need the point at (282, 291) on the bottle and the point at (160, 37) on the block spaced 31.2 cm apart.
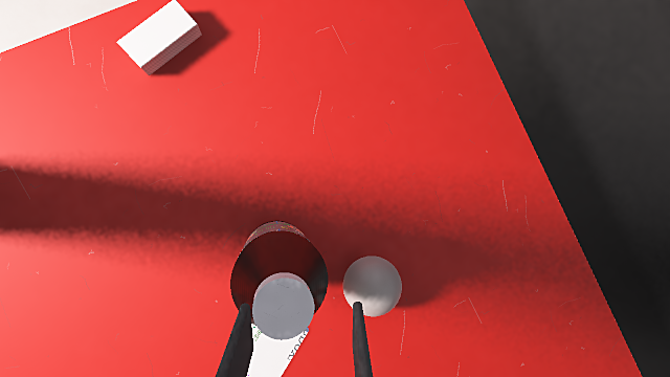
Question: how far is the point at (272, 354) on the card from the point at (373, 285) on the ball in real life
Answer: 12.9 cm

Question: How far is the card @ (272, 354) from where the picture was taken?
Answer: 35.7 cm

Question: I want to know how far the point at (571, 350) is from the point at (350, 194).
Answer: 32 cm

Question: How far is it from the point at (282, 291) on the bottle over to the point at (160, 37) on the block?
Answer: 27.3 cm

